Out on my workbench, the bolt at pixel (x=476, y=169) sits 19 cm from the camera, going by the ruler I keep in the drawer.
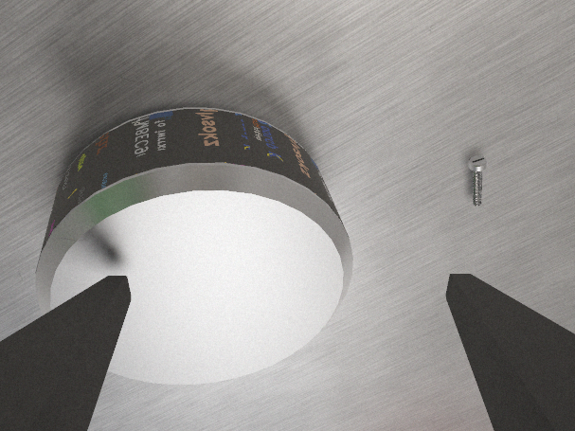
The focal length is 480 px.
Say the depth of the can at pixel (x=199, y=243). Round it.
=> 14 cm.
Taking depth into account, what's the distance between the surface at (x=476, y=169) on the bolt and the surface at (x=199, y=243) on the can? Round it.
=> 11 cm.
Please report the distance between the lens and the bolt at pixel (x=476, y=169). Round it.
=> 19 cm.
